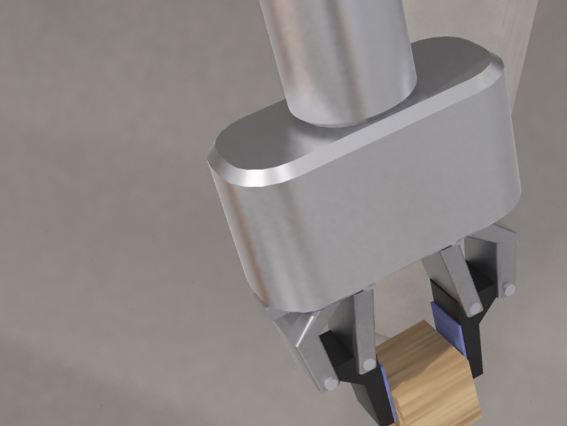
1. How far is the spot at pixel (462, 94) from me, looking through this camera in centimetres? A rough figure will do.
30 cm
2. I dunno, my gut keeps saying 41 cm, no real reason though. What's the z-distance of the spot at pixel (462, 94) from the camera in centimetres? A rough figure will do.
30 cm
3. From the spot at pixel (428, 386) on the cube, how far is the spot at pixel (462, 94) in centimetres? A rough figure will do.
11 cm
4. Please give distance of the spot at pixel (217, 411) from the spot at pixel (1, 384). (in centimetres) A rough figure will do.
34 cm
